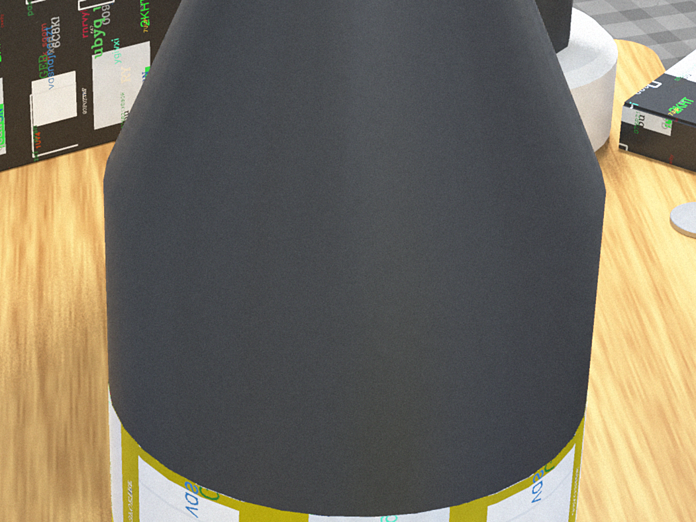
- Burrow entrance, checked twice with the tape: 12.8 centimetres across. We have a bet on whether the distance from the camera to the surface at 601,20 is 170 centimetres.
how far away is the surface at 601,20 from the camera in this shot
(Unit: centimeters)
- It's about 87.1 centimetres away.
